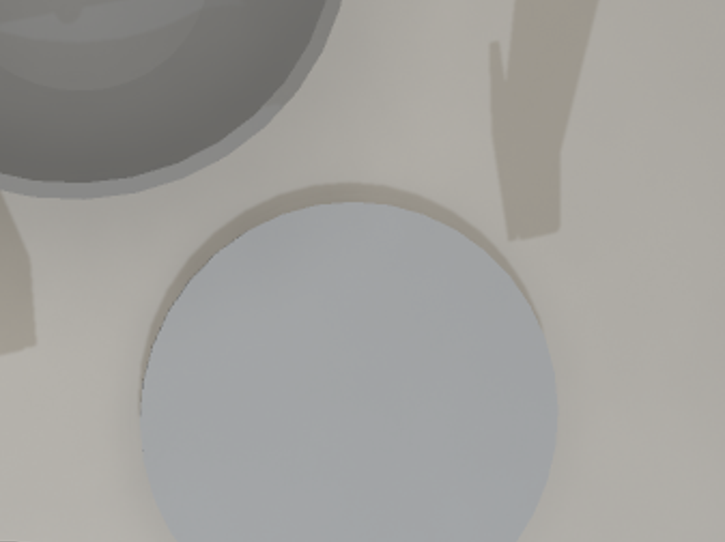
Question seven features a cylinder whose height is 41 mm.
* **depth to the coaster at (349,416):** 217 mm
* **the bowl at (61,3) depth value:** 204 mm
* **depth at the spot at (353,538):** 216 mm
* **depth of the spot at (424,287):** 221 mm
